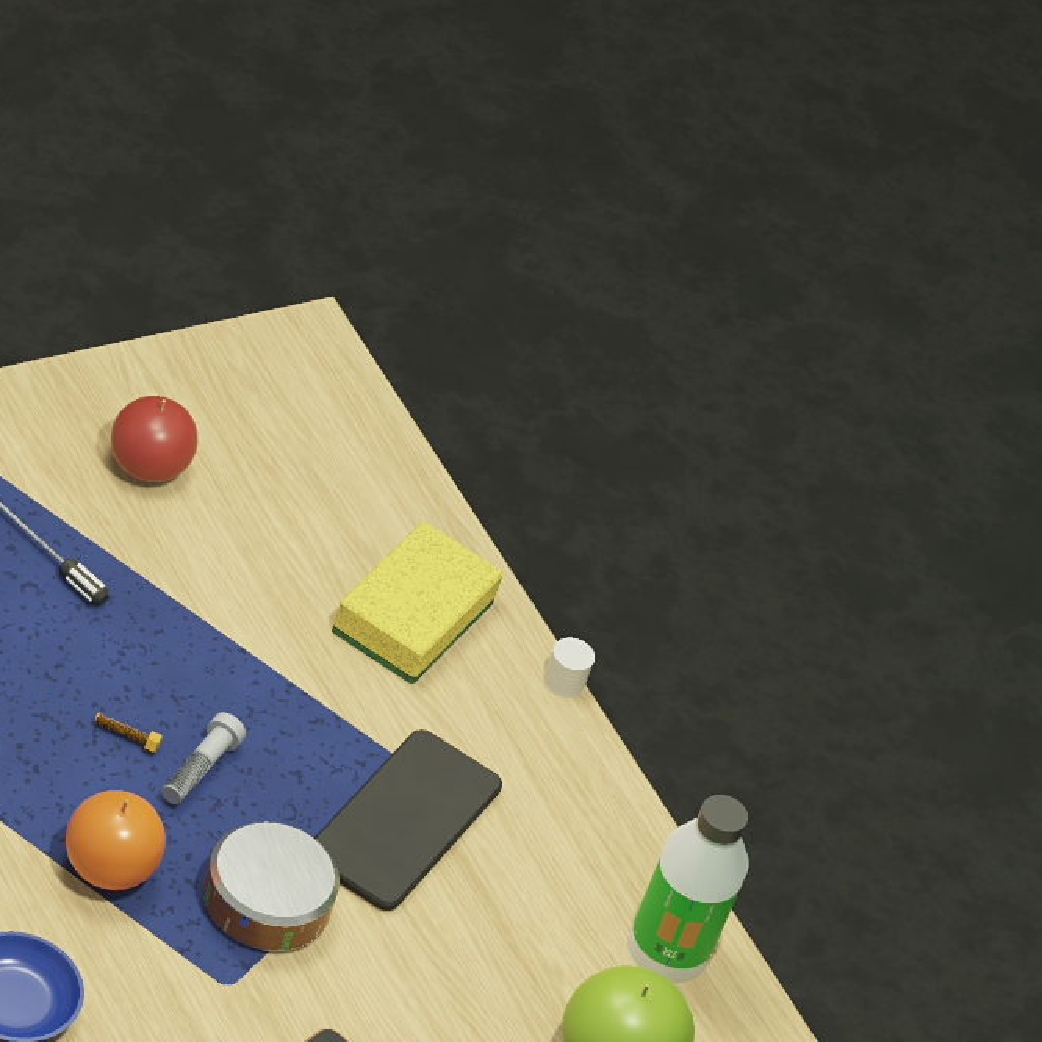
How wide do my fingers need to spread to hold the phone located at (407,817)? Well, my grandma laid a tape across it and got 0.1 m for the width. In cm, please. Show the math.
True span ≈ 10.0 cm (from the question)
So the width is 10.0 cm.
